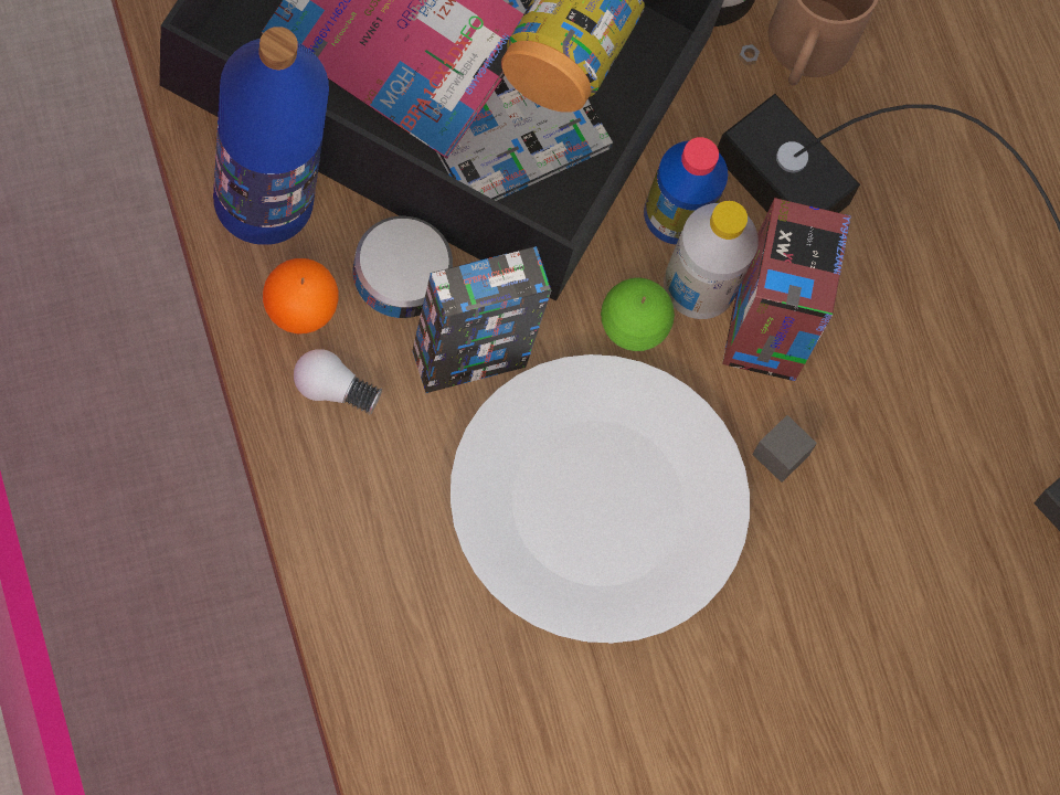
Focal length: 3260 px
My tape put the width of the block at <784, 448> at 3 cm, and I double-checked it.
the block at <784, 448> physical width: 3 cm.
